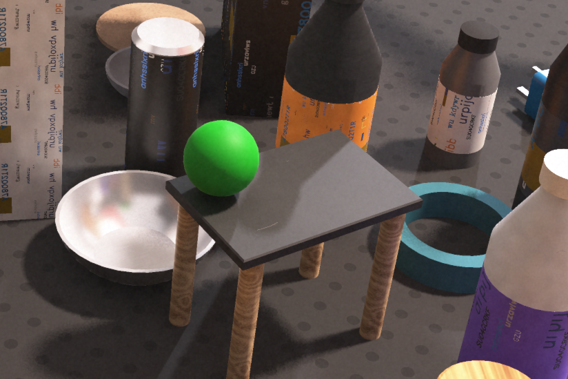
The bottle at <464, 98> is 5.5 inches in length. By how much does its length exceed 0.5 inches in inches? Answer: 5 inches
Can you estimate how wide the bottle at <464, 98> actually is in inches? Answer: 2 inches
